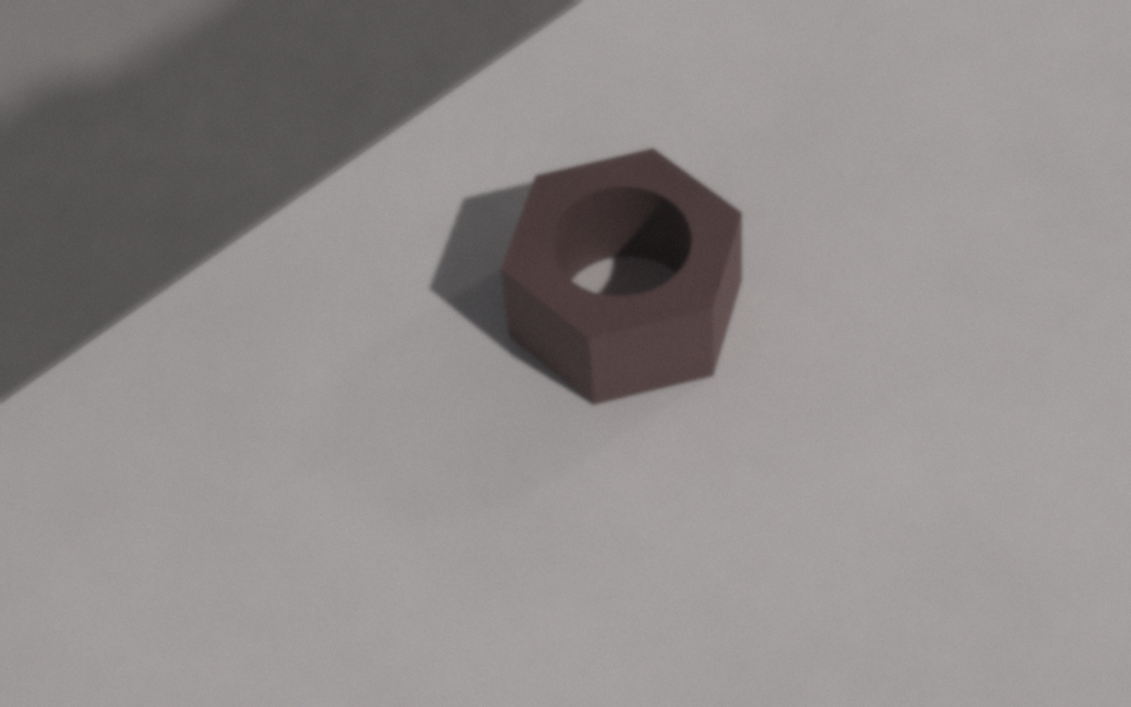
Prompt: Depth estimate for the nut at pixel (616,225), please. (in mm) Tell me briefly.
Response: Maybe 480 mm.

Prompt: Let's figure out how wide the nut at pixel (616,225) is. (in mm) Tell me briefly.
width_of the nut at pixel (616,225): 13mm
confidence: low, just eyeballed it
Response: About 43 mm across.

